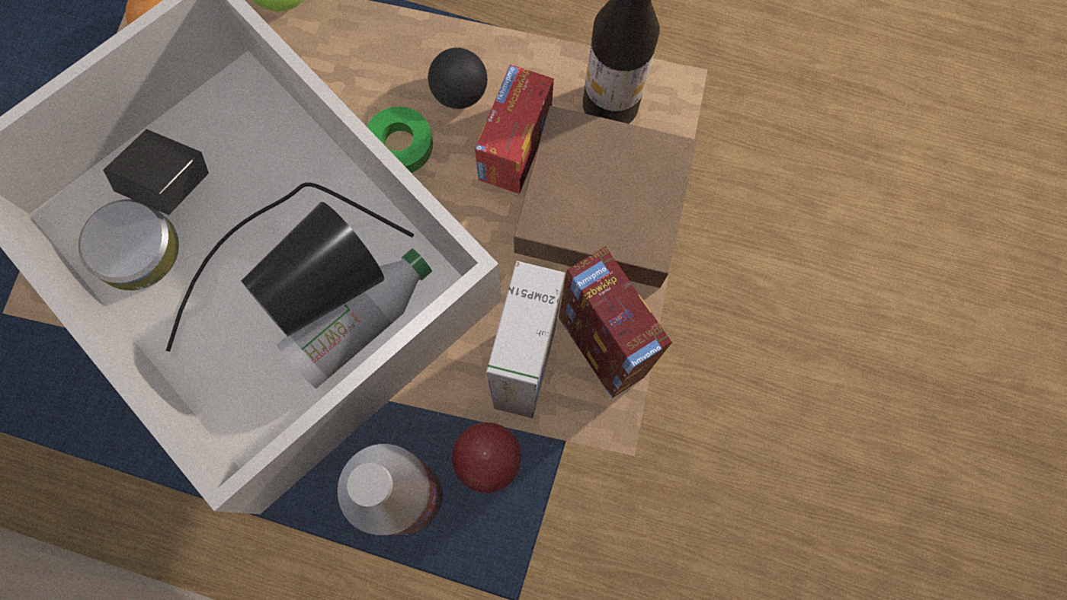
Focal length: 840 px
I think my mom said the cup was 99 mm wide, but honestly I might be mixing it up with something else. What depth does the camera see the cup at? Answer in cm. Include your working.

Actual span ≈ 9.8 cm
Edge pixels: (266, 312), (357, 236)
Span in the image = √((357 − 266)² + (312 − 236)²) = 119 px
Depth = focal length × actual span / span in the image = 840 × 9.8 / 119 = 69.2 cm
